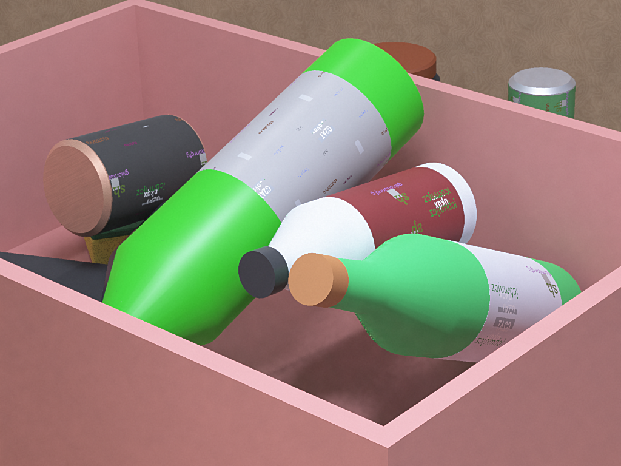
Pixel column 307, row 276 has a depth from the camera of 0.98 m.
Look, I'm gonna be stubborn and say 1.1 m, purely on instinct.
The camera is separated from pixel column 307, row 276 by 0.98 m.
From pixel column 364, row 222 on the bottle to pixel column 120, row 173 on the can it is 0.24 m.
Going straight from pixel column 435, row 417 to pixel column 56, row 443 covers 0.28 m.
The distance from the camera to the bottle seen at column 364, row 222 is 1.1 m.
